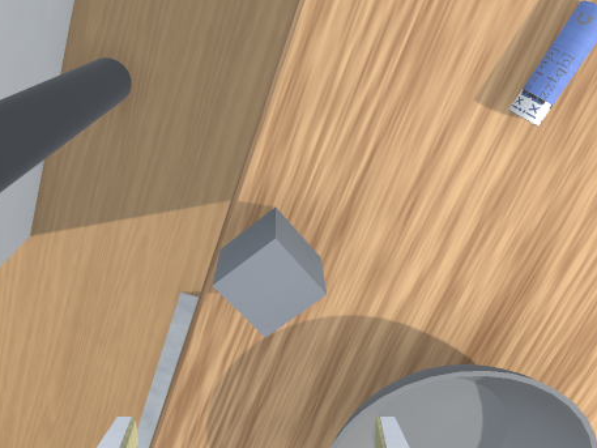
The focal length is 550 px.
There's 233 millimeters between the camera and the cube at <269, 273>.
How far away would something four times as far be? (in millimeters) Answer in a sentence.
It works out to 932 millimeters.
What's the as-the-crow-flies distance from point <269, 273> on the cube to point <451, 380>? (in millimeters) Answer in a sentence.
It comes to 131 millimeters.
